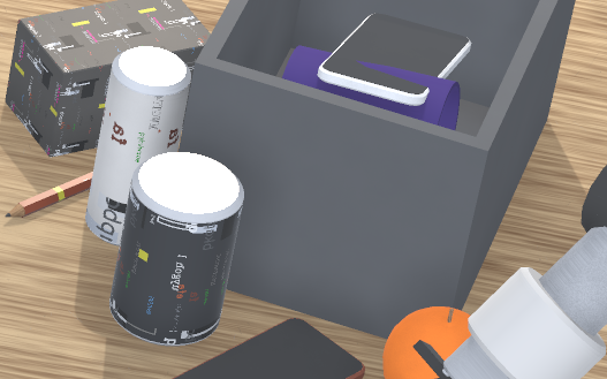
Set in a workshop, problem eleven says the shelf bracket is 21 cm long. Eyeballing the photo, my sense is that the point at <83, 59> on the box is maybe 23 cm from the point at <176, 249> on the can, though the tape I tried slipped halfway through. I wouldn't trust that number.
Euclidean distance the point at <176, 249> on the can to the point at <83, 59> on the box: 22 cm
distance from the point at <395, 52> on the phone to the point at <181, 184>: 25 cm
